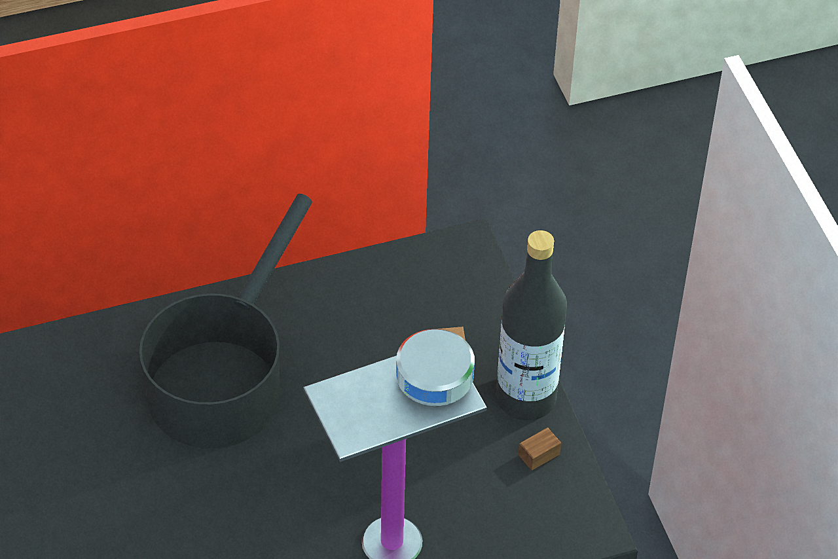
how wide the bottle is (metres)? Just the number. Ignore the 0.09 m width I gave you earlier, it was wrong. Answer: 0.07
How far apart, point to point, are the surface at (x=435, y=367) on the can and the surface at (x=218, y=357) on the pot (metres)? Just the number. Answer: 0.49
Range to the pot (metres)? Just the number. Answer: 2.87
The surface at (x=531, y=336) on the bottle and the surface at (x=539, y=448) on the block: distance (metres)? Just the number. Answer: 0.16
